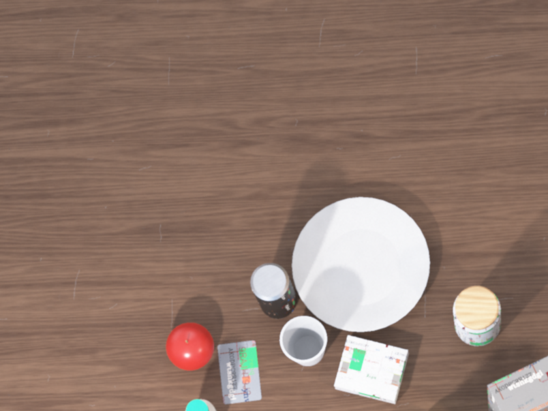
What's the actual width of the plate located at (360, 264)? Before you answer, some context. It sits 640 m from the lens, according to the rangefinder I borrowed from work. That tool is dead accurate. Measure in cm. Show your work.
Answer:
640 m can't be right, so I'll go by the picture.
Depth ~ 348.5 cm
Edges: (299, 295), (422, 233)
Span in the image = sqrt((422 - 299)**2 + (295 - 233)**2) = 138 px
Focal length ~ 2460 px
Physical span = depth * span in the image / focal length = 348.5 * 138 / 2460 = 19.6 cm
